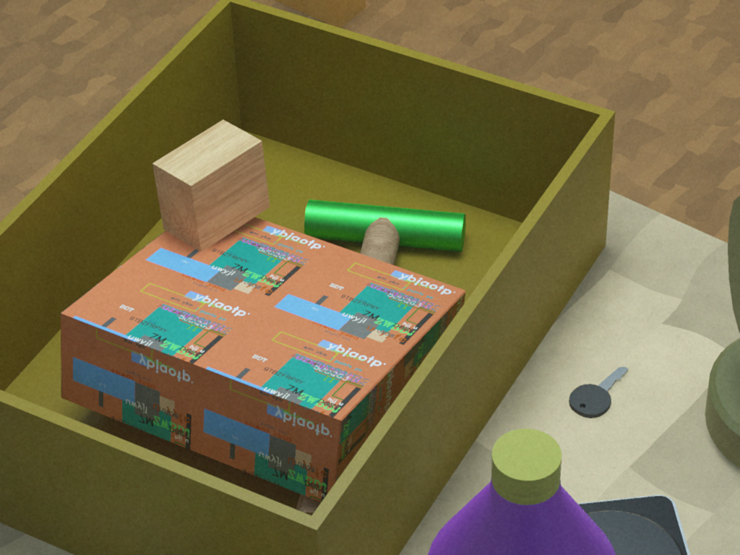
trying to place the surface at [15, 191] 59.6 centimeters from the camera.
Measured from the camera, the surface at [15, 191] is 271 centimeters away.
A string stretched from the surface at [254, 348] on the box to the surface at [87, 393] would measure 11.6 centimeters.
